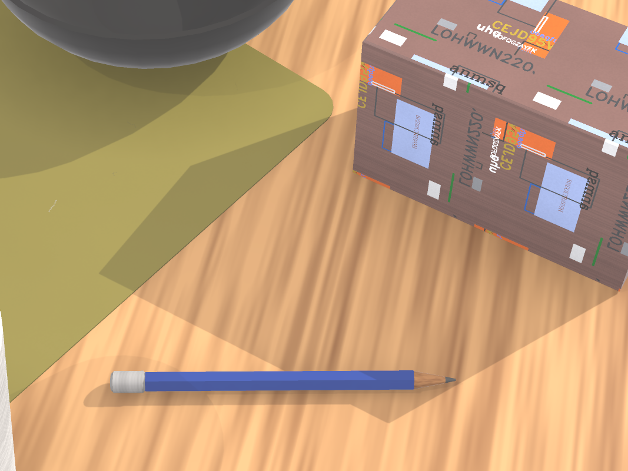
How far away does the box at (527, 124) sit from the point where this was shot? 0.459 m
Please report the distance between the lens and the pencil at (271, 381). 0.461 m
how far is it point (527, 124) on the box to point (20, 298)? 0.202 m
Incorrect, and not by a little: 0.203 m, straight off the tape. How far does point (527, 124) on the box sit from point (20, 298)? 0.203 m
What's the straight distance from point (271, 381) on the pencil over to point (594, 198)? 0.136 m
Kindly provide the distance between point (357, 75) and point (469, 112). 0.109 m
